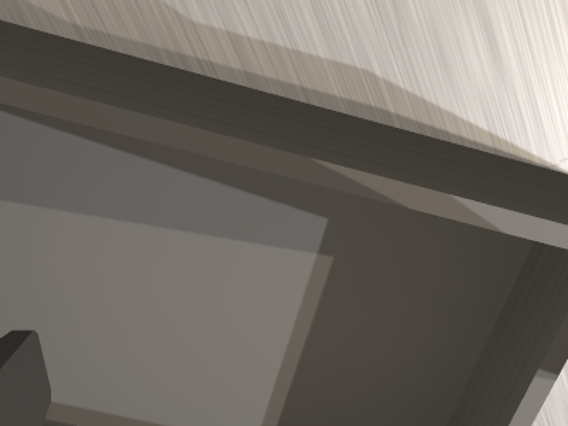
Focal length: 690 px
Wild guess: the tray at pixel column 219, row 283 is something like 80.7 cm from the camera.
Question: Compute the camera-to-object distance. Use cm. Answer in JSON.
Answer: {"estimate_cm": 14.1}

